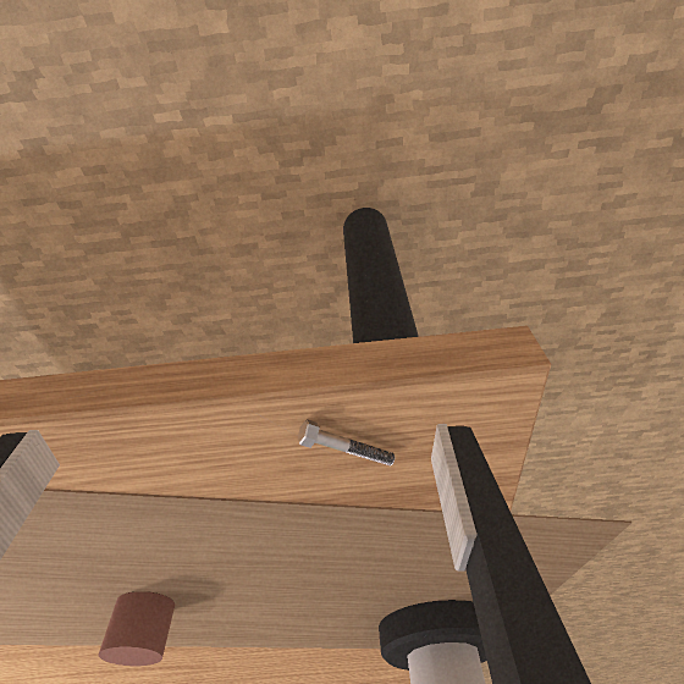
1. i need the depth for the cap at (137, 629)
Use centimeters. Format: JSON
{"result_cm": 25.9}
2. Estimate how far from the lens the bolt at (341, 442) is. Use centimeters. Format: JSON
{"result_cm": 17.9}
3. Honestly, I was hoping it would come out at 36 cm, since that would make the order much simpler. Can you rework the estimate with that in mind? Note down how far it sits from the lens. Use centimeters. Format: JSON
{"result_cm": 17.9}
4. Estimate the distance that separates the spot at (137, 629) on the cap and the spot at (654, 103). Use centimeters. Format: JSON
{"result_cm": 101.3}
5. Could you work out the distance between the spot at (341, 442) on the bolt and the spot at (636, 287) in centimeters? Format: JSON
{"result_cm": 107.1}
